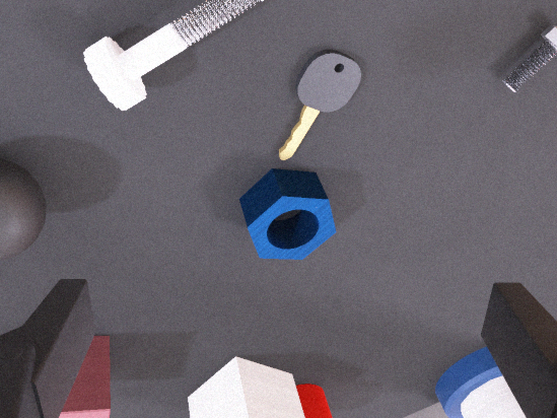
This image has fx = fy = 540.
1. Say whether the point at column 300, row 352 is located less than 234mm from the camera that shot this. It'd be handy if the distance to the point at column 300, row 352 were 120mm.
No.
